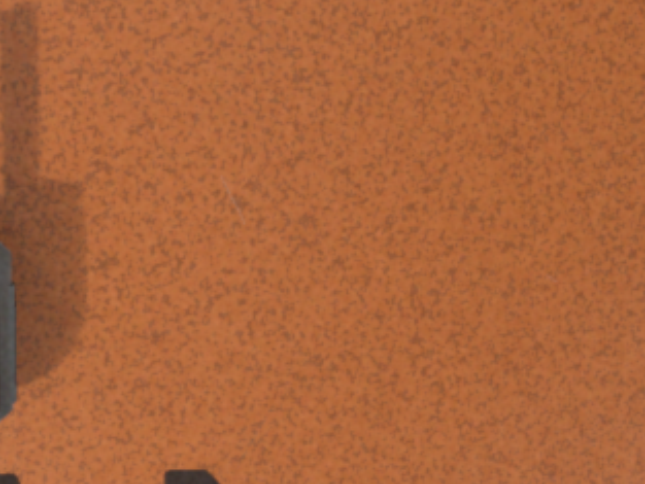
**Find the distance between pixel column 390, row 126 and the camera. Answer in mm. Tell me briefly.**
245 mm or so.

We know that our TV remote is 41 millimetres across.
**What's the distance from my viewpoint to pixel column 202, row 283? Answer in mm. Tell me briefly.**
238 mm from the camera.

